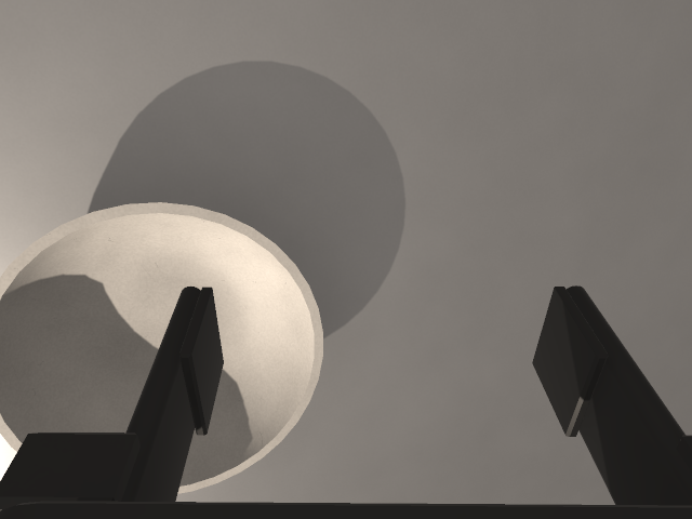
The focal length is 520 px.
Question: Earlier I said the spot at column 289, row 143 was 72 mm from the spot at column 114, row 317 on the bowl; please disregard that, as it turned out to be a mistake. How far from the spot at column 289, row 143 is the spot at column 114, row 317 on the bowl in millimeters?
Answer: 81

